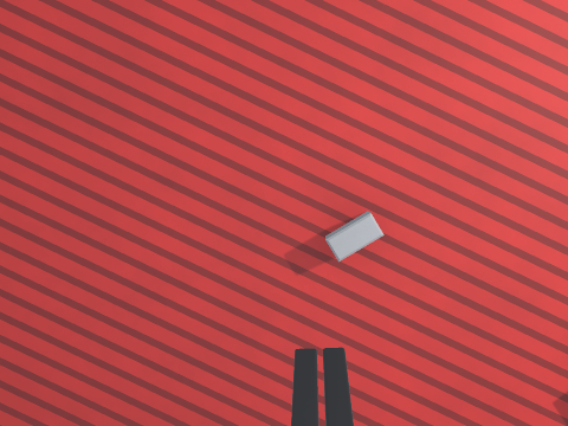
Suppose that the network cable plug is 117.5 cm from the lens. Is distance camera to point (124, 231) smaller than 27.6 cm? No
